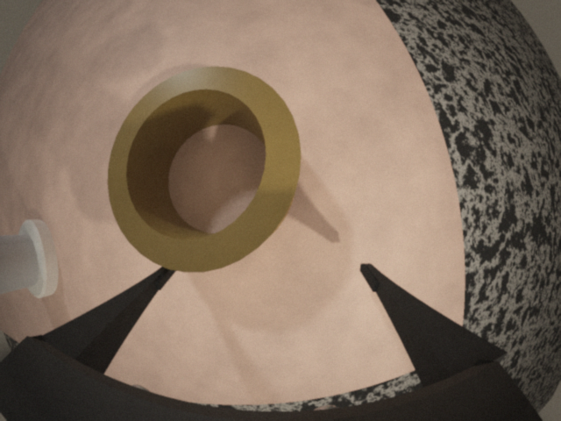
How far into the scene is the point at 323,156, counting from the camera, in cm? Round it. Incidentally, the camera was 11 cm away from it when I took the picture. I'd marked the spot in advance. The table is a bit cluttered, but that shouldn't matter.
11 cm
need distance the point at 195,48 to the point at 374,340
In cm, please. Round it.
about 21 cm
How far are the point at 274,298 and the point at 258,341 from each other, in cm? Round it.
about 3 cm
